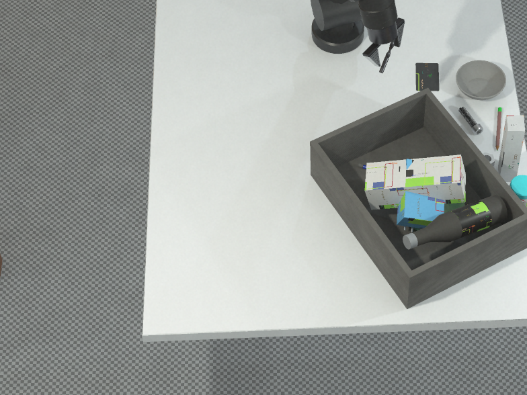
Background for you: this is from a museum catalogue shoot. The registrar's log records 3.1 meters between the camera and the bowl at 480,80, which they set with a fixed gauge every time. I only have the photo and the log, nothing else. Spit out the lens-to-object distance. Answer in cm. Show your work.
Distance = 310.0 cm, as given
So the depth is 310.0 cm.
